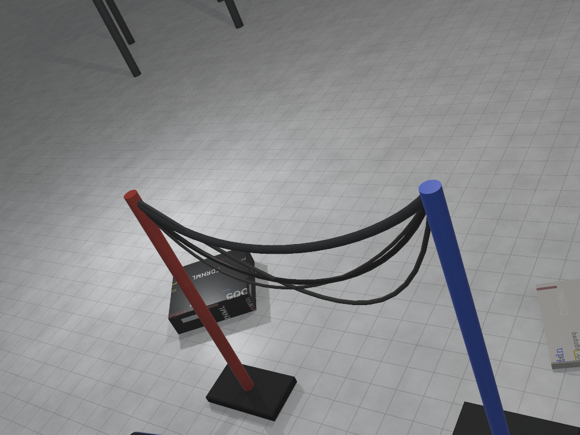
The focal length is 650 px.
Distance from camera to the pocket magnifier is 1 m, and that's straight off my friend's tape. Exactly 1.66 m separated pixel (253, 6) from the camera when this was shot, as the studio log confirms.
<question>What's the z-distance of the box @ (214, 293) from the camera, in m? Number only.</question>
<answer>0.77</answer>
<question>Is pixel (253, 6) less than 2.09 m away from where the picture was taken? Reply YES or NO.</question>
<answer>YES</answer>
